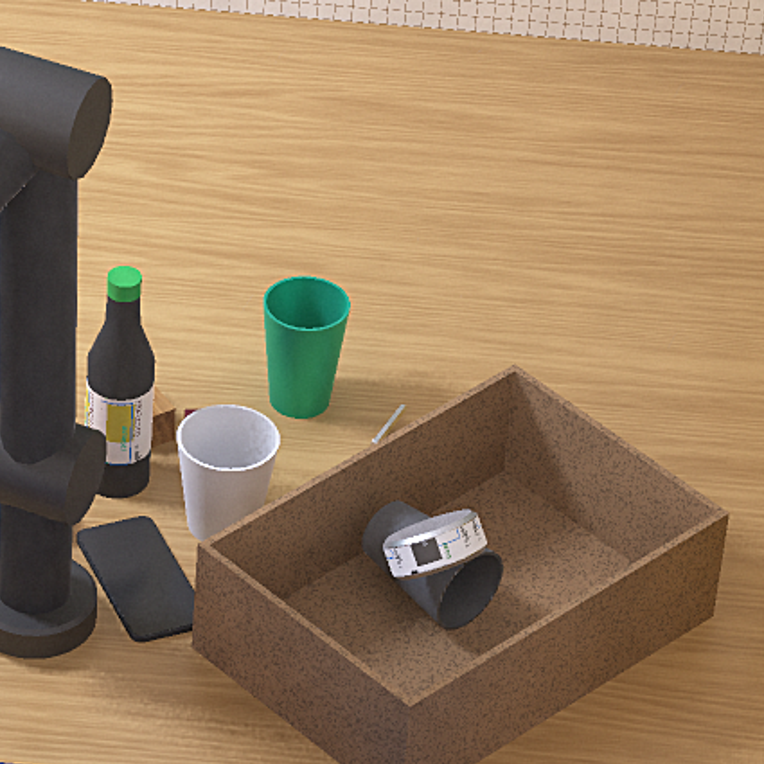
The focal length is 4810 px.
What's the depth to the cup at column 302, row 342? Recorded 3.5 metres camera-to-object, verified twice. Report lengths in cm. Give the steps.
Depth = 350.0 cm (given)
No estimate is needed, so the answer is 350.0 cm.
